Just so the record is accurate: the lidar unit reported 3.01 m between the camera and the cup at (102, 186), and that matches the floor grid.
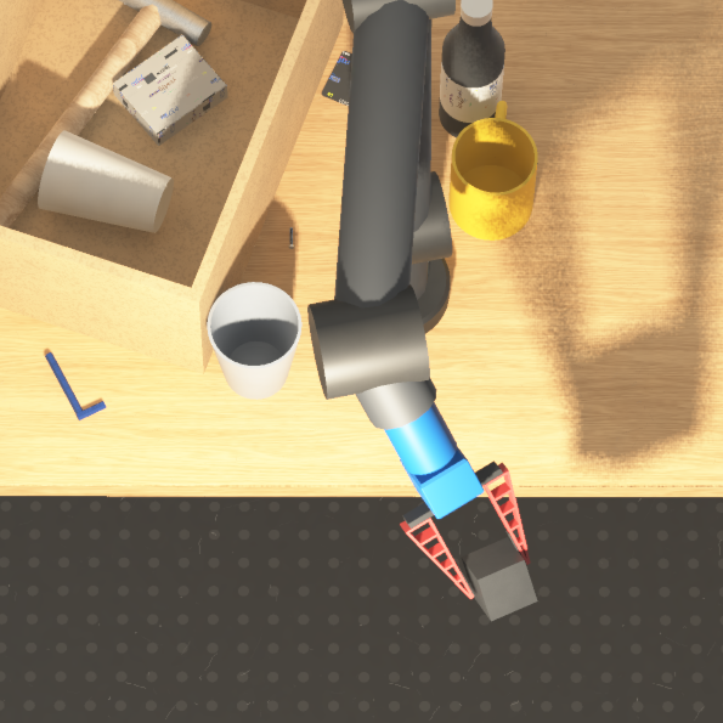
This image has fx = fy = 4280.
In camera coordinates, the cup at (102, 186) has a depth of 3.01 m.
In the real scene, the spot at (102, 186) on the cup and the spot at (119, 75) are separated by 0.11 m, point to point.
